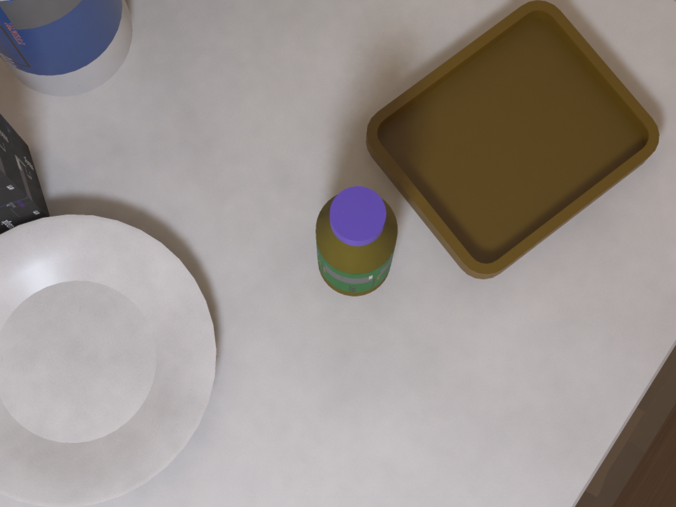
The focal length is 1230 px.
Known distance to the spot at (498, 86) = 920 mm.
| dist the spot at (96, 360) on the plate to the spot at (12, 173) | 153 mm. |
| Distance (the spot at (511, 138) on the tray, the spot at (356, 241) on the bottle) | 215 mm. |
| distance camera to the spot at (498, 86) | 920 mm. |
